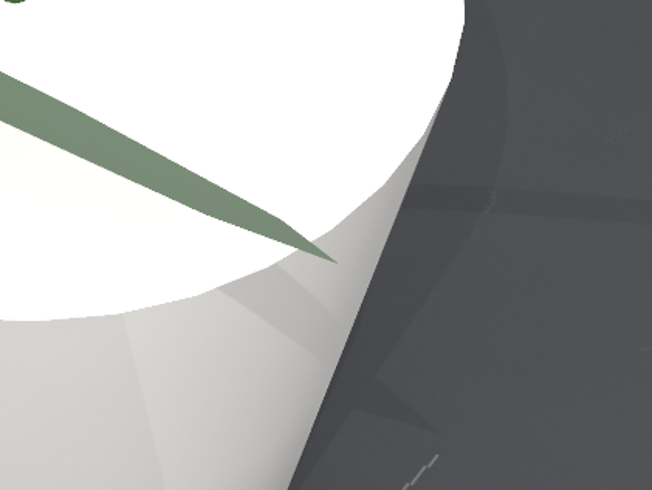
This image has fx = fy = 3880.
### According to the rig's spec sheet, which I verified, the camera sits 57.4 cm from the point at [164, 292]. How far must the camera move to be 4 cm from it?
That comes to 53.4 cm.

